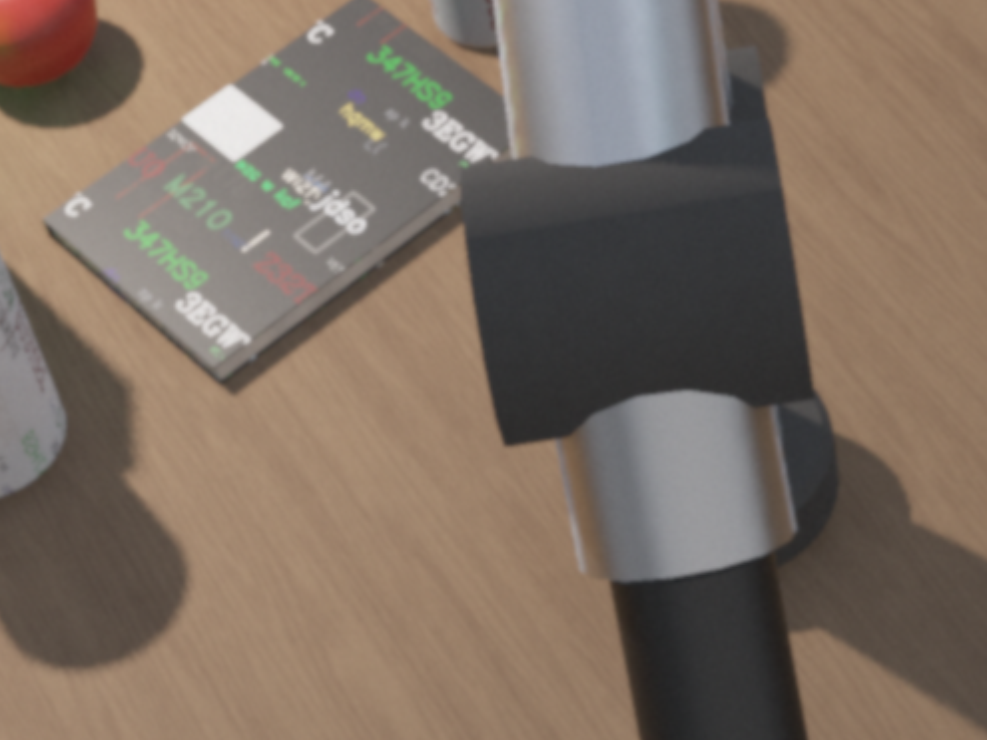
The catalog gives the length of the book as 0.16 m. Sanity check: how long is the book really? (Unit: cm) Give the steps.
Real span ~ 16.0 cm (given)
Answer: 16.0 cm
